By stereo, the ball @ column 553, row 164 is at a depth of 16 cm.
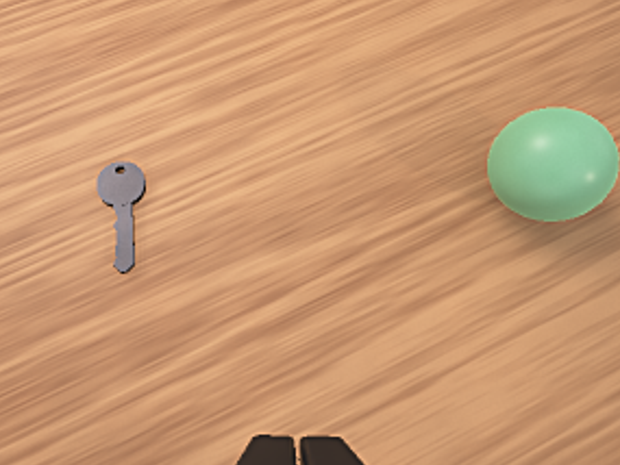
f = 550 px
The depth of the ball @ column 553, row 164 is 16 cm.
